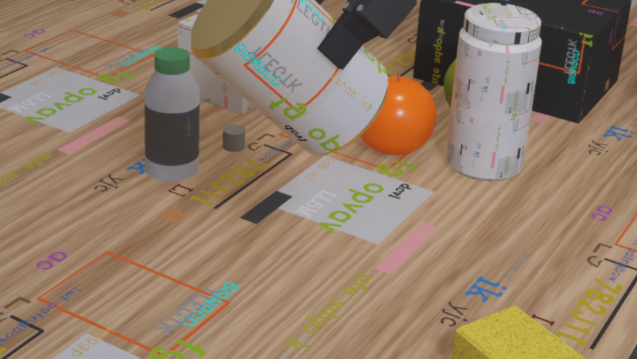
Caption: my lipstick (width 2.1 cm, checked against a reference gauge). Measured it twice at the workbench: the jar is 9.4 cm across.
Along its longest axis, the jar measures 21.1 cm.
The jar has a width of 9.4 cm.
